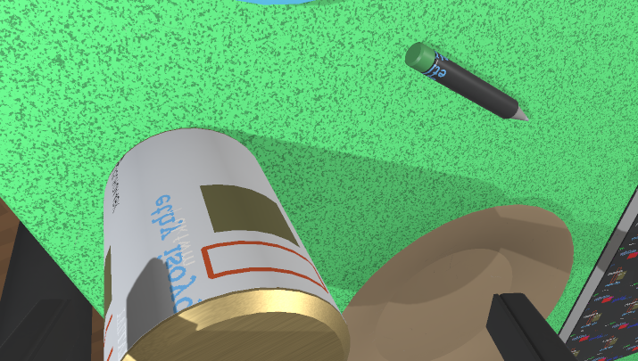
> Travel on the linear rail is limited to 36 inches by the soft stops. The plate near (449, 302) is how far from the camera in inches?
13.6 inches
